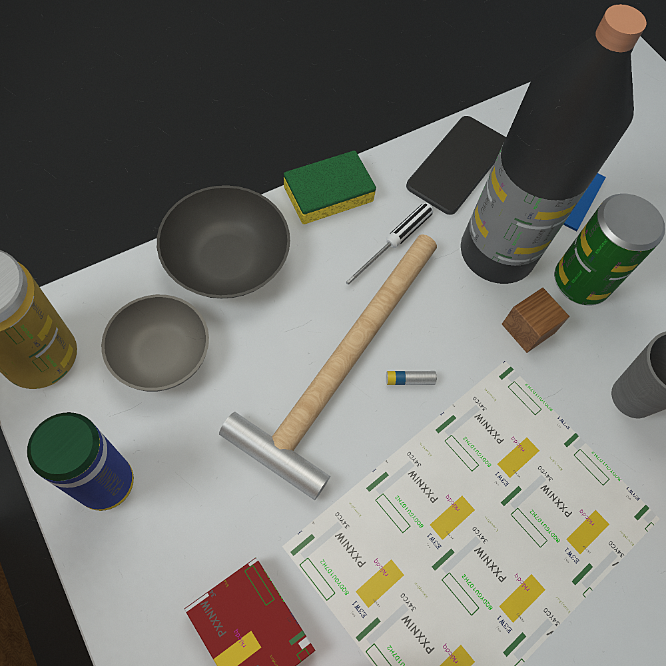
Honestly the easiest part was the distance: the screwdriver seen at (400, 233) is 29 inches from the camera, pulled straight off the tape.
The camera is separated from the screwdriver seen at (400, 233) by 29 inches.
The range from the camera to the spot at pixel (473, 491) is 25 inches.
